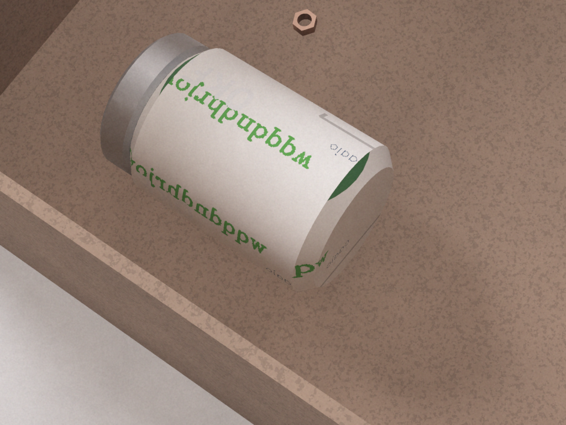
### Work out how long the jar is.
about 11.5 centimetres

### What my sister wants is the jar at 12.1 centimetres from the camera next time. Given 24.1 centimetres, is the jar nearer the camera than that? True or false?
false

